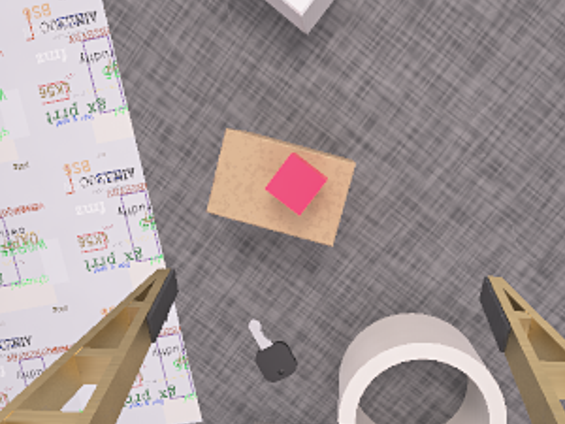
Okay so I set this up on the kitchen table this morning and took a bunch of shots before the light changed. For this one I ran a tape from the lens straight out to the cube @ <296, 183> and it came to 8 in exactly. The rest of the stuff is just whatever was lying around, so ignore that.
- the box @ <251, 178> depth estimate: 8.8 in
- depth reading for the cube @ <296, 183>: 8 in
